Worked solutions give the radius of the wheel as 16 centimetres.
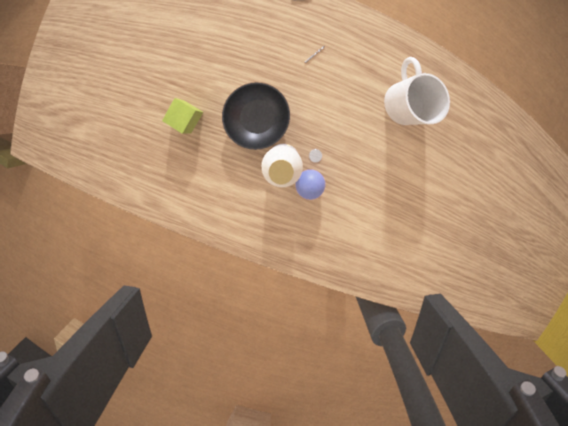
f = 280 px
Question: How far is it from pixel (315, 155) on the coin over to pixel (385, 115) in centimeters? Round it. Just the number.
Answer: 15

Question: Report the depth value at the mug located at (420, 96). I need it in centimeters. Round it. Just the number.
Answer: 45

